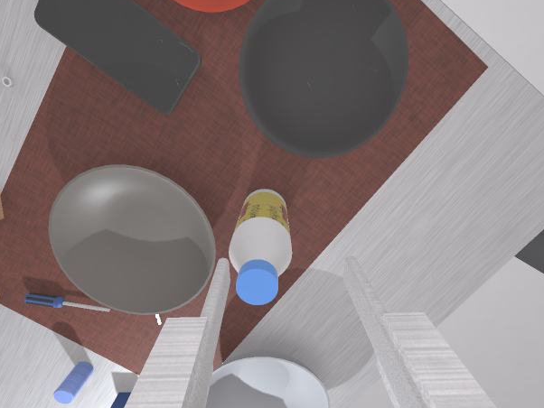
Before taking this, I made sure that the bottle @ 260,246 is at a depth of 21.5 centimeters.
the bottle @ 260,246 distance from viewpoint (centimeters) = 21.5
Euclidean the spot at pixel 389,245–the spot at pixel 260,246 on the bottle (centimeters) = 22.5
